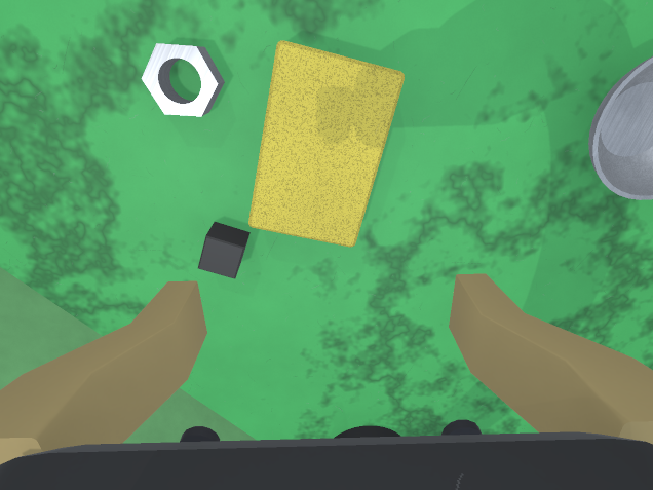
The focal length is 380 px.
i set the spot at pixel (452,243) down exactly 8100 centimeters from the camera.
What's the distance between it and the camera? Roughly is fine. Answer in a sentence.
8100 centimeters can't be right. It looks like about 30 centimeters.
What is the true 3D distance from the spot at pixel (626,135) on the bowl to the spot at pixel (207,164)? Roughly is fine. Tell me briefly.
Around 29 centimeters, point to point.
